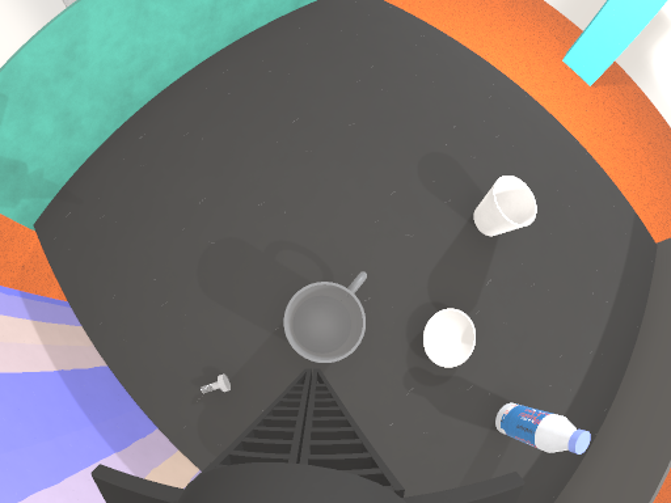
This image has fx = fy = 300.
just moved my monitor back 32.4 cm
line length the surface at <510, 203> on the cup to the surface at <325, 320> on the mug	34.9 cm
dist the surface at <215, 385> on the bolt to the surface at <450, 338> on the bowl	33.7 cm
